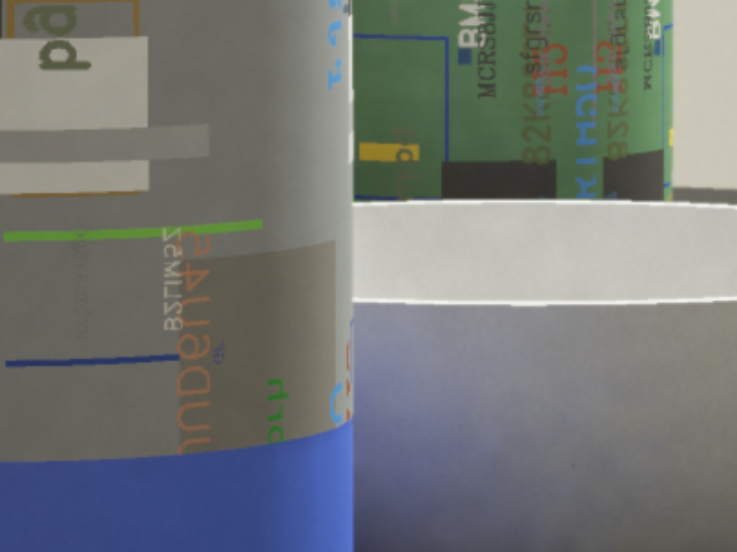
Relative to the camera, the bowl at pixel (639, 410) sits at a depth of 73.8 centimetres.
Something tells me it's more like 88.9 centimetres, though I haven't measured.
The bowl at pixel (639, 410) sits 73.8 centimetres from the camera.
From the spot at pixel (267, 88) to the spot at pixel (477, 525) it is 9.5 centimetres.
